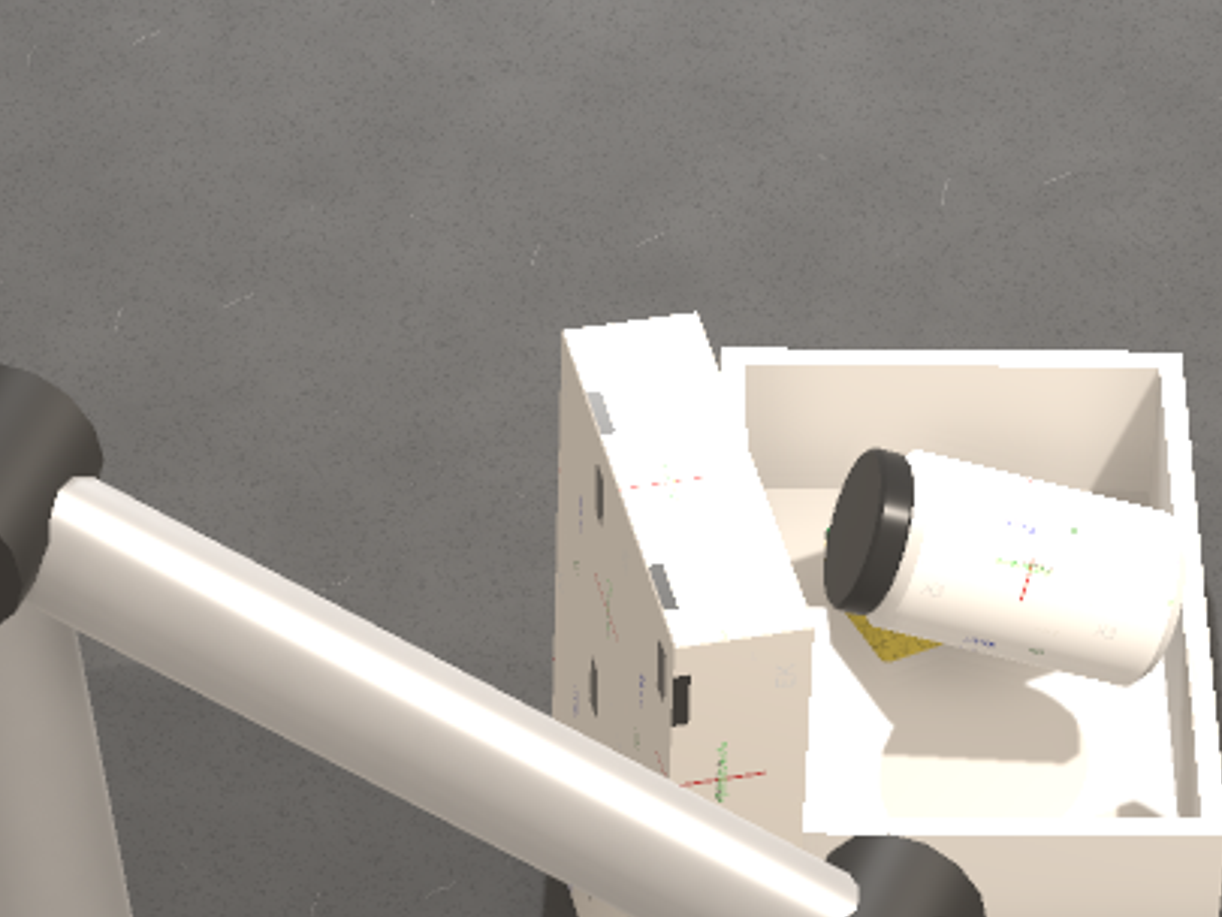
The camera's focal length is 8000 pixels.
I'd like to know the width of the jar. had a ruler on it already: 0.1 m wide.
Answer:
0.1 m
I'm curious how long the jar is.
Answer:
0.2 m
